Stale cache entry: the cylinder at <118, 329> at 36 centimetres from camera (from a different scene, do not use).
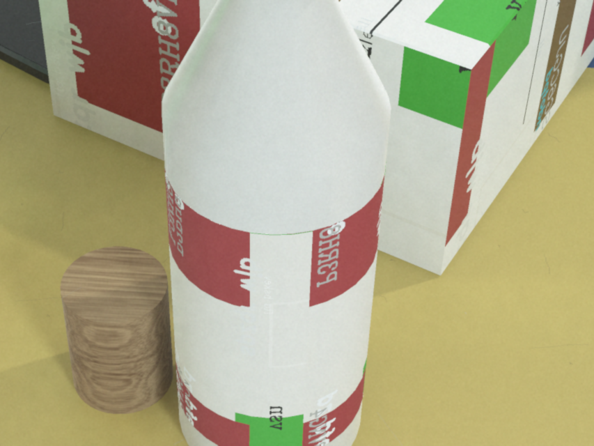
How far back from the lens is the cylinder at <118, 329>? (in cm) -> roughly 41.2 centimetres
